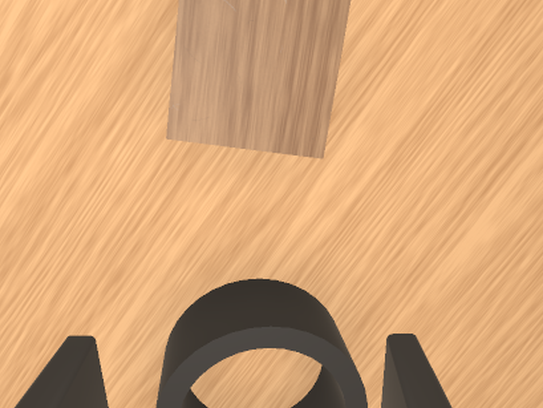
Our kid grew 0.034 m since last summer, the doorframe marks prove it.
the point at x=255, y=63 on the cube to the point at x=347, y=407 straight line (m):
0.157
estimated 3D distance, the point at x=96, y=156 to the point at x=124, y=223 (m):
0.035
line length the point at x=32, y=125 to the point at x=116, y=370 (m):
0.131
